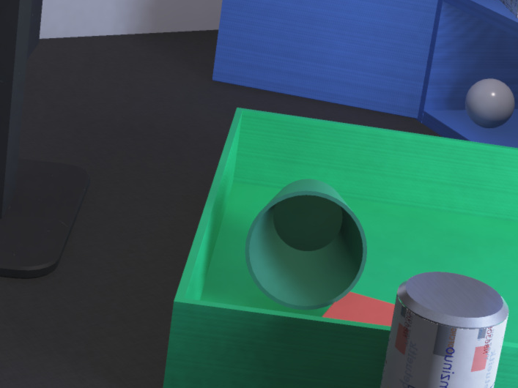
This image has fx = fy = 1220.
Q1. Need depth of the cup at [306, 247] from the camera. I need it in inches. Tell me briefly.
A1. Maybe 39 inches.

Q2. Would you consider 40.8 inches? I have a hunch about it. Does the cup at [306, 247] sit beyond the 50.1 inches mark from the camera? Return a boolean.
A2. False

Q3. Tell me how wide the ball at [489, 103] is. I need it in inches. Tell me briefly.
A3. The ball at [489, 103]: about 2.1 inches.

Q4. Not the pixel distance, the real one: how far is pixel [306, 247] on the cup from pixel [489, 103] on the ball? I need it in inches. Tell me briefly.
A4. Close to 17 inches.

